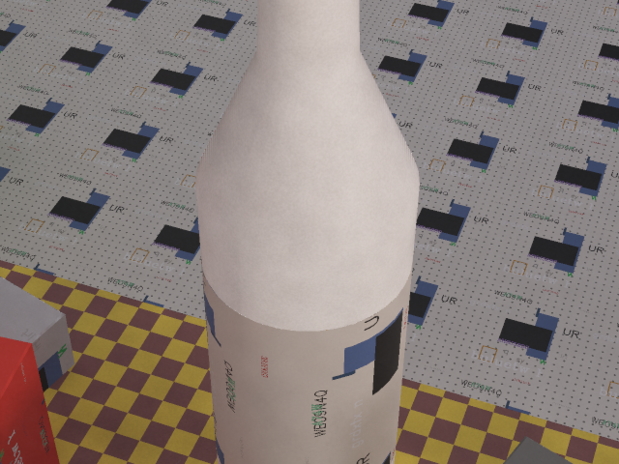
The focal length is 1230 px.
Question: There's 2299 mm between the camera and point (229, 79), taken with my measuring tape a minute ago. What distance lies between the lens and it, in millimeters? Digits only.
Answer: 2299

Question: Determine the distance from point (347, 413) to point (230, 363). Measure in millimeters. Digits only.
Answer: 47

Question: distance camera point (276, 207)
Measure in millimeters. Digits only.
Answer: 387

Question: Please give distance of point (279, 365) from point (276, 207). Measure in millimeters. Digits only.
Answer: 70

